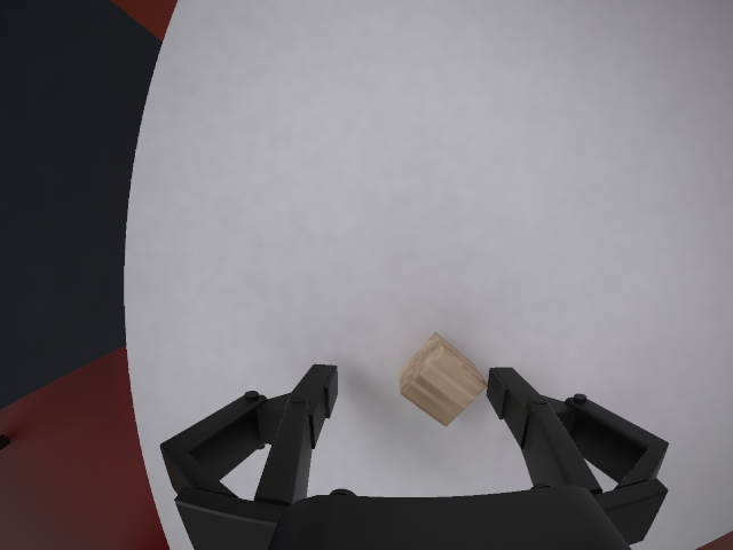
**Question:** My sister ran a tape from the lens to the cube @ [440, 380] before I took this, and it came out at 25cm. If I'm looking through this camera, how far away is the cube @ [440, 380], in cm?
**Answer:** 25cm

